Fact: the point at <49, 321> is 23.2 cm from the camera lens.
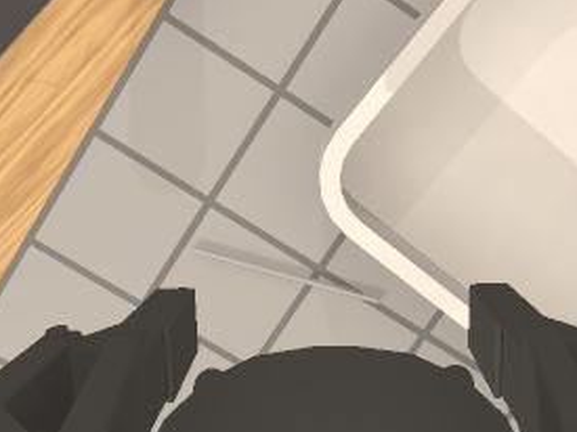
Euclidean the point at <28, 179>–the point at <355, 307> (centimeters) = 13.3
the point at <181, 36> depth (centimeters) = 20.2
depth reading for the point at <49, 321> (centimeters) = 23.2
